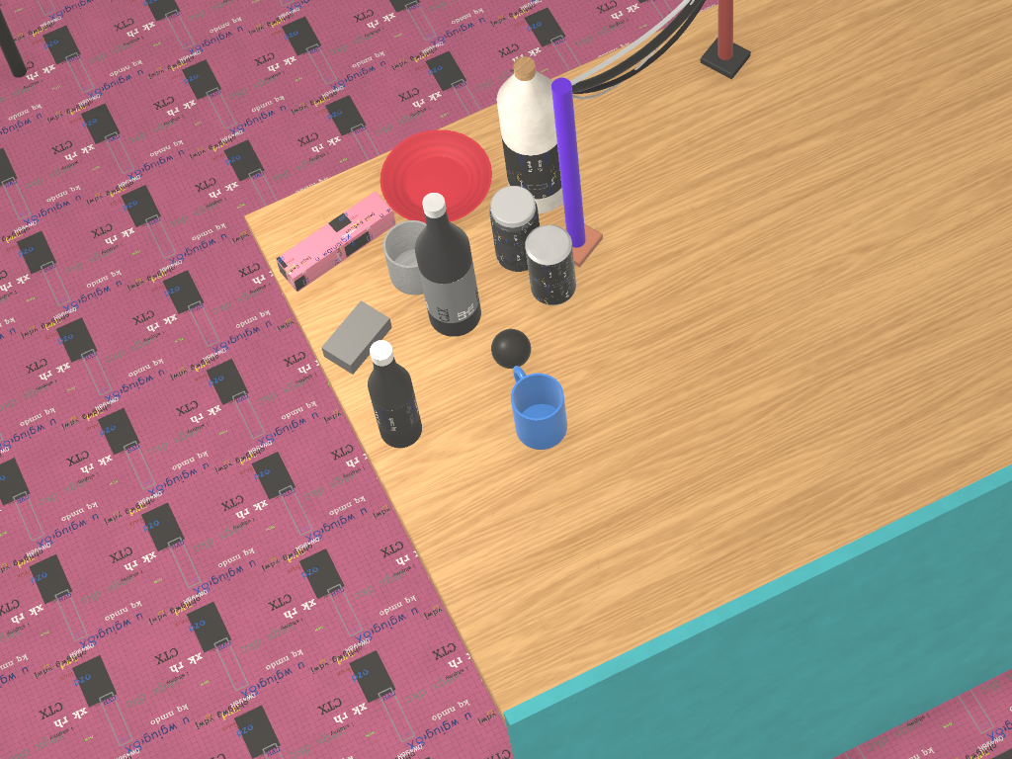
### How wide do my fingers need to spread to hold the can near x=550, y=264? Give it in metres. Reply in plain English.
Maybe 0.07 meters.

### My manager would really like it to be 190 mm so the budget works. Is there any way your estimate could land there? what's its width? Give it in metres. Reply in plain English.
My estimate is 0.07 meters.

